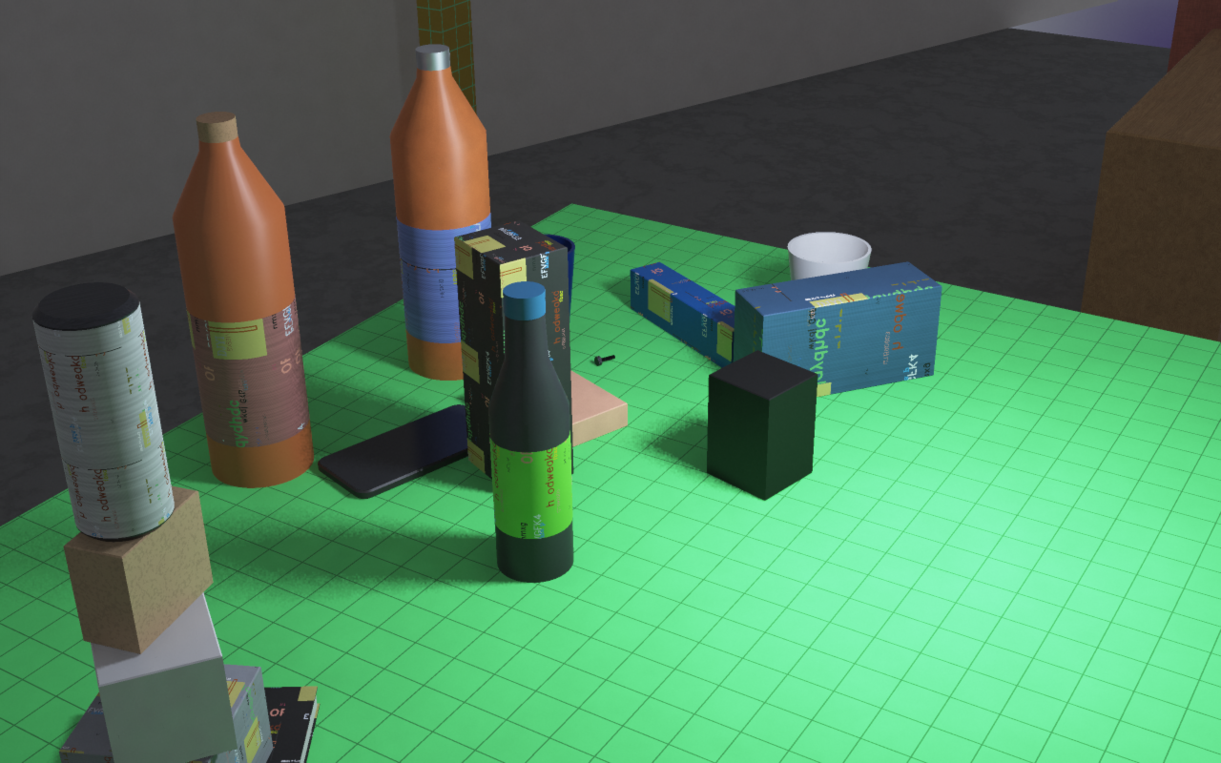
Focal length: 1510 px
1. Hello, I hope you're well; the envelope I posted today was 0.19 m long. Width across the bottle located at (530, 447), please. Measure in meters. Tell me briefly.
0.059 m wide.
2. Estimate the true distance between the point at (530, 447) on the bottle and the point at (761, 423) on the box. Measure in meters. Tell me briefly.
Somewhere around 0.22 m.
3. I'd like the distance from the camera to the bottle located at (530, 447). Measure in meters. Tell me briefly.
About 1.096 m.
